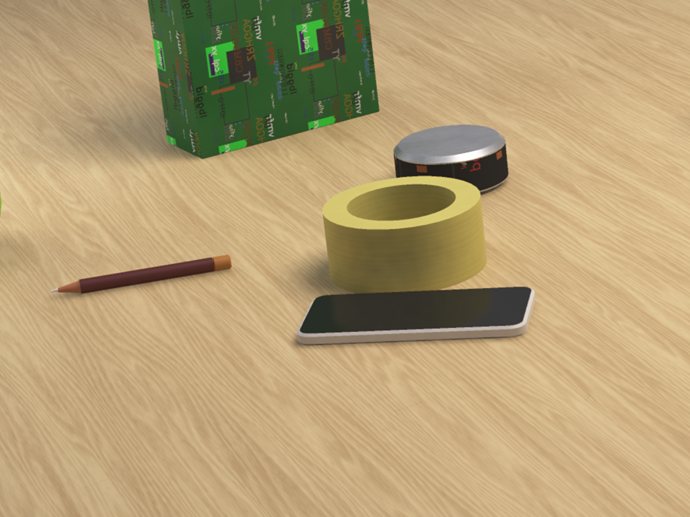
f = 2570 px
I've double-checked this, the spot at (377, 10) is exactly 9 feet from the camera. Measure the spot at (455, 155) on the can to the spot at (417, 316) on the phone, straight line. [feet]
1
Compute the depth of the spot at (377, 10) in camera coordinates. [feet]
9
